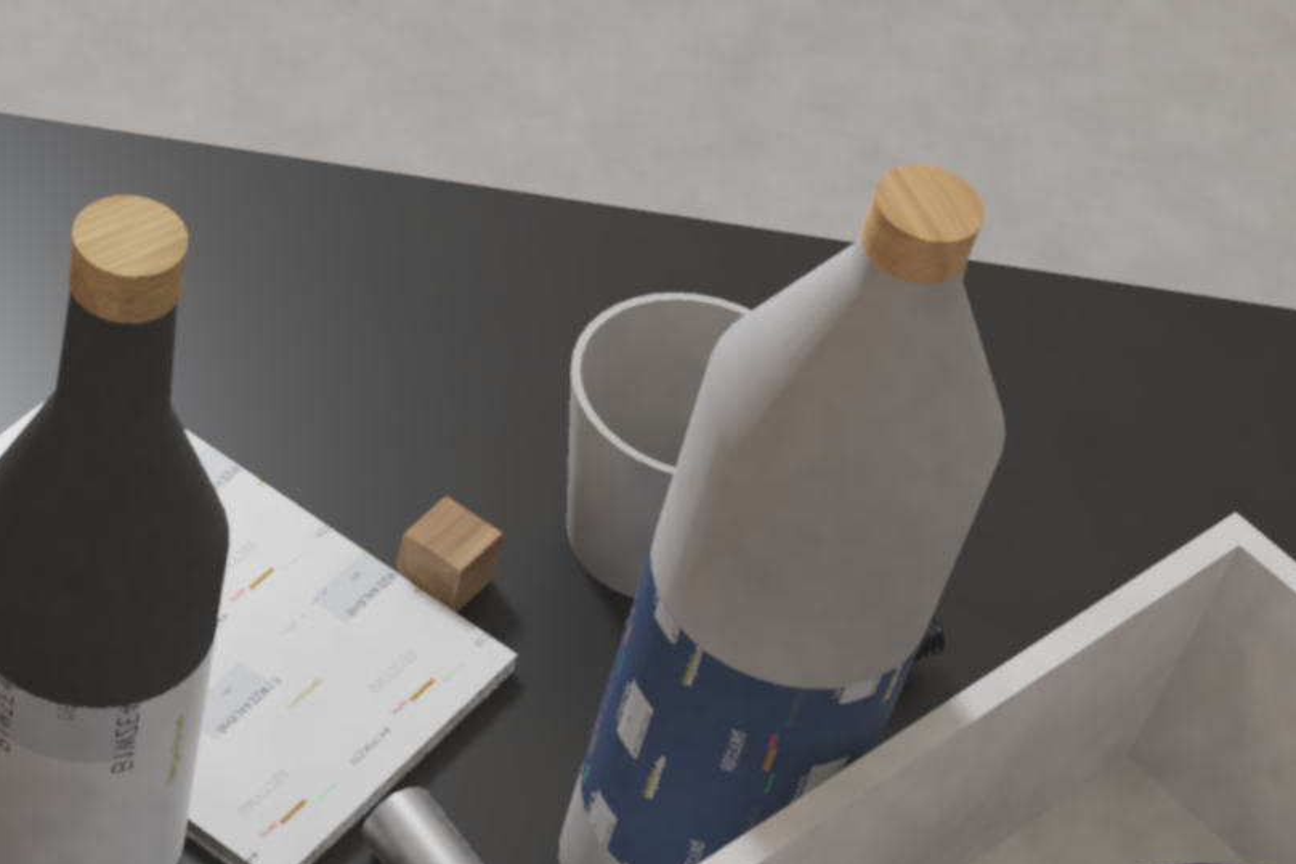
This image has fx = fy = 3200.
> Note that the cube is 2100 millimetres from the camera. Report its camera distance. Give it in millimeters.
2100
